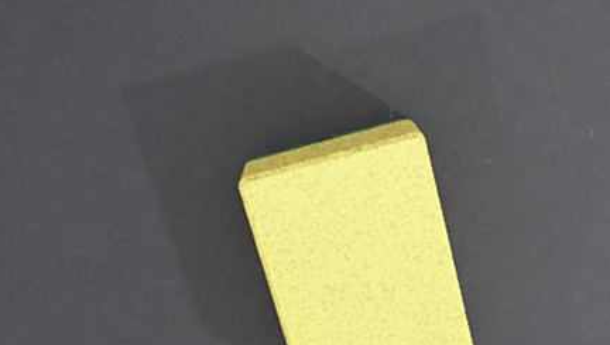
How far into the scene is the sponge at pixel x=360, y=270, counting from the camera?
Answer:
The sponge at pixel x=360, y=270 is at a depth of 305 mm.
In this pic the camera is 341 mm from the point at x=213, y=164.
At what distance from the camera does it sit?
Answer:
The distance between the lens and the point at x=213, y=164 is 341 mm.
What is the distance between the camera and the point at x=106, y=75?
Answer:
The distance between the lens and the point at x=106, y=75 is 332 mm.
